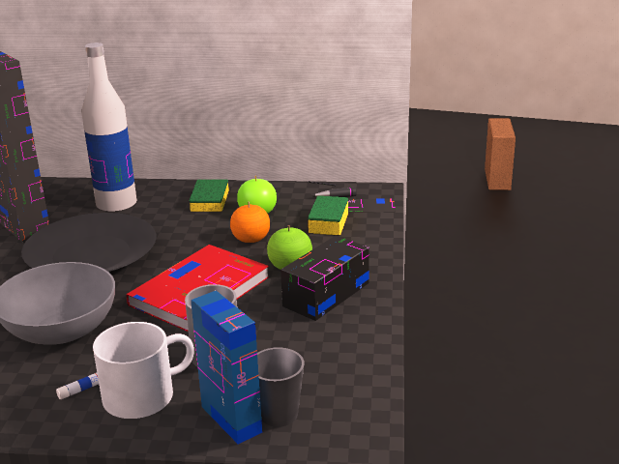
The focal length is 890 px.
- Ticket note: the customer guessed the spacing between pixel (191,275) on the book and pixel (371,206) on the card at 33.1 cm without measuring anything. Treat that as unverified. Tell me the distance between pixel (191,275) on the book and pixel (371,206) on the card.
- 39.8 cm
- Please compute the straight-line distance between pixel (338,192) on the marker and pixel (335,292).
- 37.1 cm
